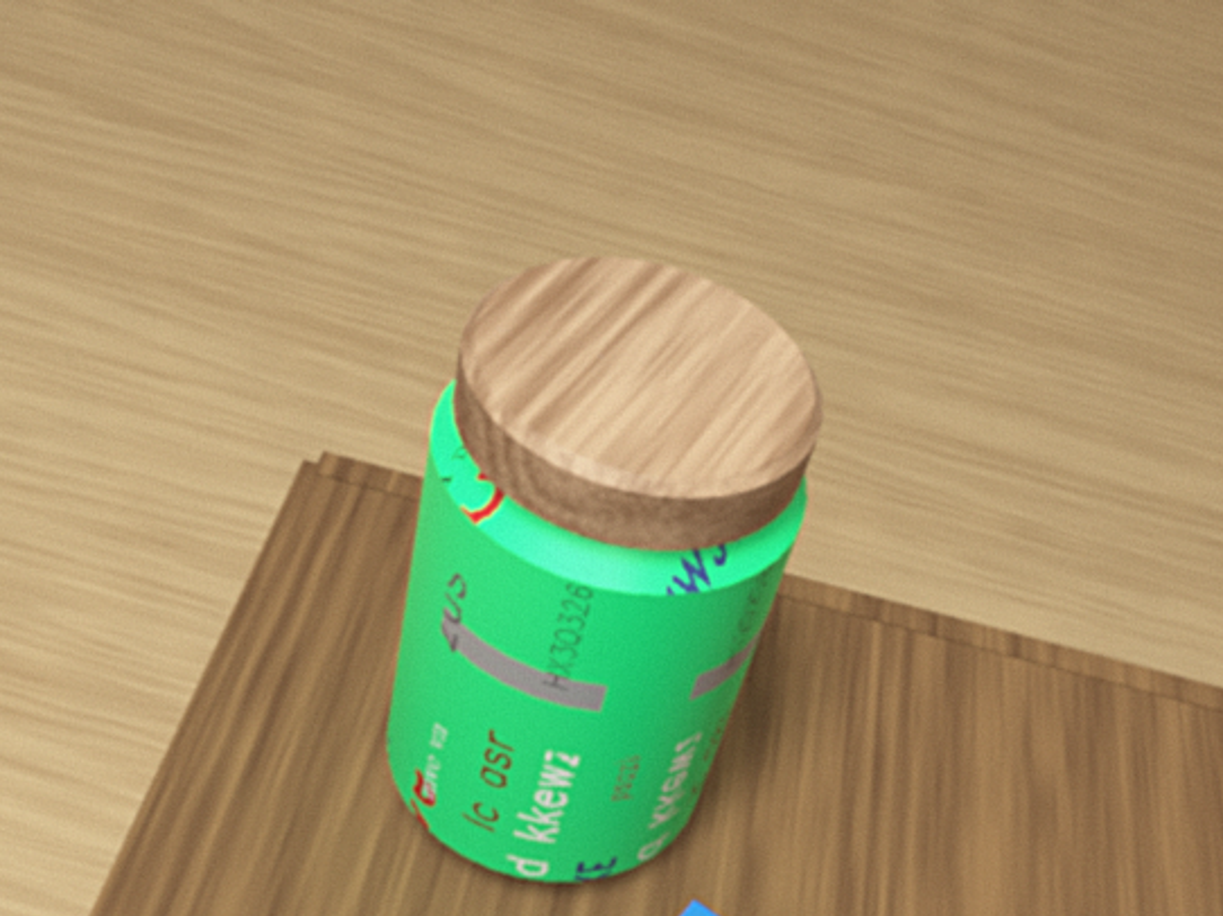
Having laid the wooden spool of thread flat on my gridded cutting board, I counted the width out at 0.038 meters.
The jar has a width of 0.06 meters.
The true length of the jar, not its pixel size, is 0.113 meters.
